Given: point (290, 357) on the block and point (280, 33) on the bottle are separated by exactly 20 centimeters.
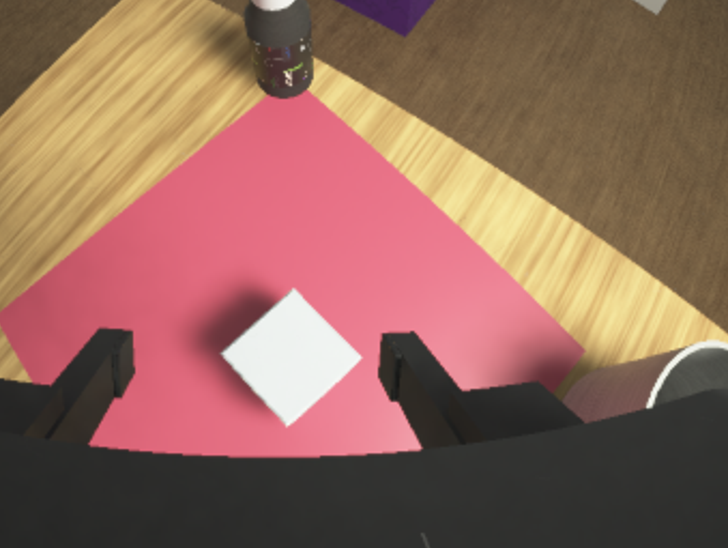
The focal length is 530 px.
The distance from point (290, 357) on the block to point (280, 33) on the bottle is 20 centimeters.
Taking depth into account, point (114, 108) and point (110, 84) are 2.6 centimeters apart.
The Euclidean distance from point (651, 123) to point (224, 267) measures 128.5 centimeters.
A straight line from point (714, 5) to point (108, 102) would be 188.4 centimeters long.
